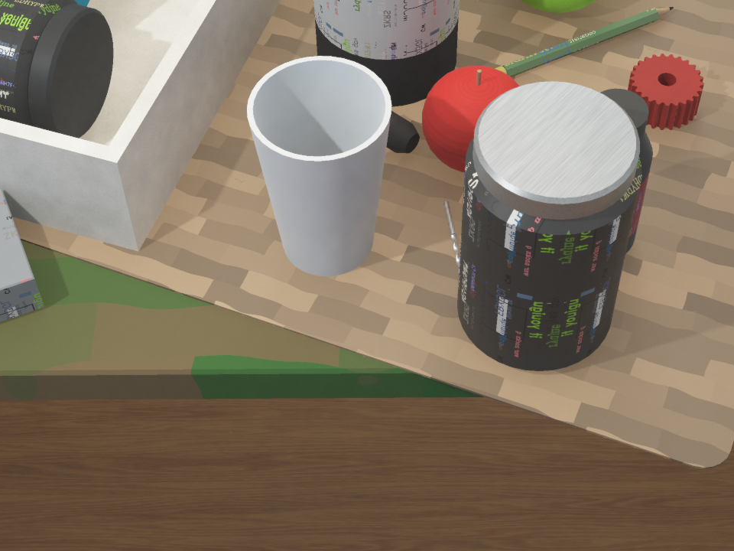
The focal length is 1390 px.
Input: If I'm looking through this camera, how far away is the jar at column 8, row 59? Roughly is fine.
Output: 30in
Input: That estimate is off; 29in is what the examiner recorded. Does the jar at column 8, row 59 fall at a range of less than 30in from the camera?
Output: yes
